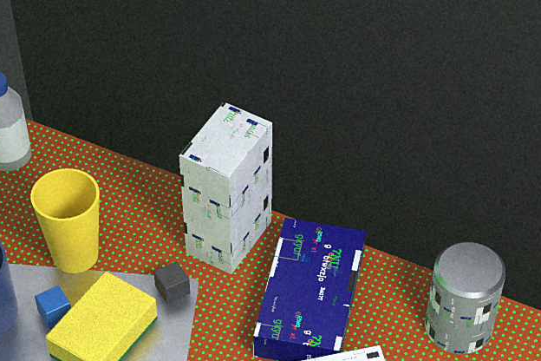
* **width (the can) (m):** 0.07
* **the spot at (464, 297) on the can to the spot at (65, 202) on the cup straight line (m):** 0.46
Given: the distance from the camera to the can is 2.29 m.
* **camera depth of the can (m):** 2.29
